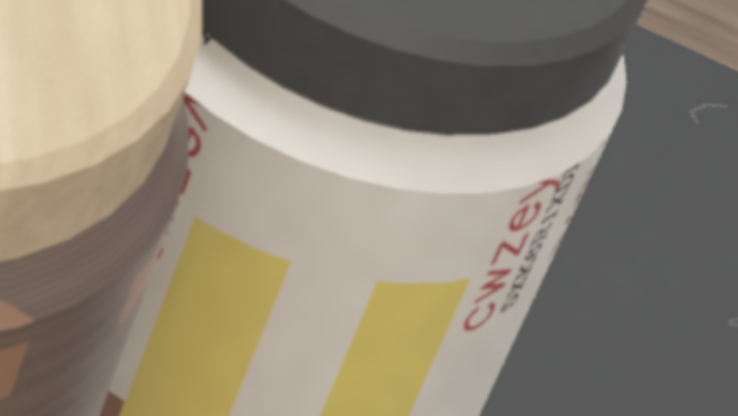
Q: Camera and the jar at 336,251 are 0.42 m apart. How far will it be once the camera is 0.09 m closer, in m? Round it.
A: 0.33 m.
